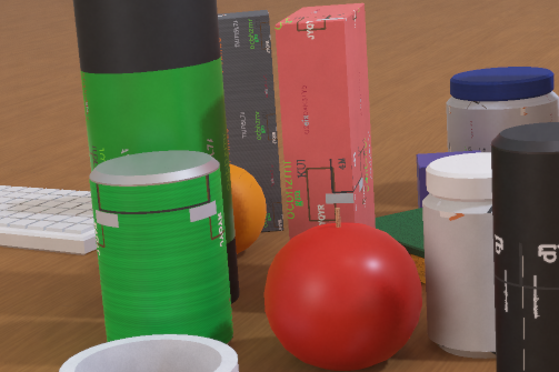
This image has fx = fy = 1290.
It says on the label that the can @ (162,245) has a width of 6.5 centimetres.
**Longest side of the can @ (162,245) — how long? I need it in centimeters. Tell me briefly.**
9.5 centimetres end to end.

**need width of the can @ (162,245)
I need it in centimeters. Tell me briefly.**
6.5 centimetres wide.

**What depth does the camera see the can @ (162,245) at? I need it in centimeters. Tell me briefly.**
Depth: 63.1 centimetres.

